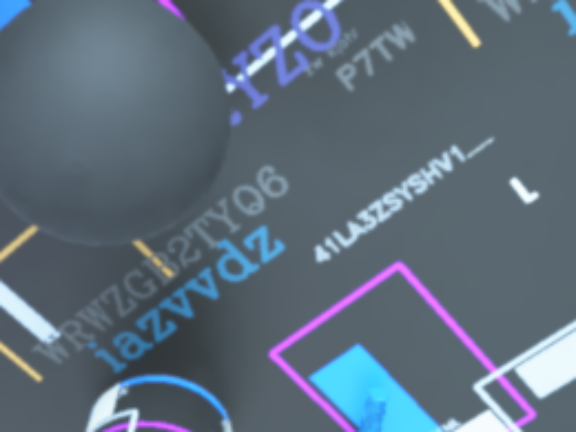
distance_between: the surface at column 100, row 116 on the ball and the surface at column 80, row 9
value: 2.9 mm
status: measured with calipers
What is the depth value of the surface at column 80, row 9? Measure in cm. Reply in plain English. 20.8 cm, roughly.
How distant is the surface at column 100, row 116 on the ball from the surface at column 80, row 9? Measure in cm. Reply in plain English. It looks closer to 2.9 cm, so I'd double-check that 2.9 mm.
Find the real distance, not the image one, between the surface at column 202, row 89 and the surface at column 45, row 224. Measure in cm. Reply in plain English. My estimate is 5.3 cm.
